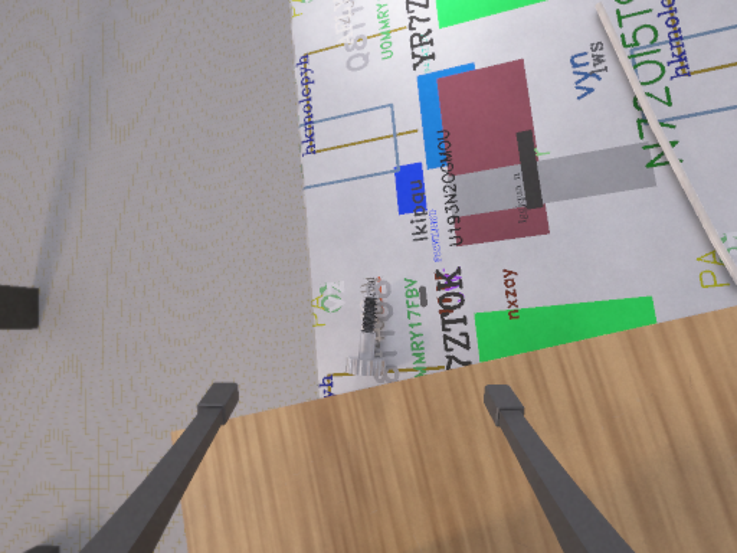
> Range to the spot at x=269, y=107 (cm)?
~129.2 cm.
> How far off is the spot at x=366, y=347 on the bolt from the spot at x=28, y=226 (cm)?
~176.9 cm.
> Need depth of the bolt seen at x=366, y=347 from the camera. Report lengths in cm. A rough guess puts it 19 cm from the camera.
~20.7 cm.
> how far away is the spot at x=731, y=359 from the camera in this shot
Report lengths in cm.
~17.8 cm.
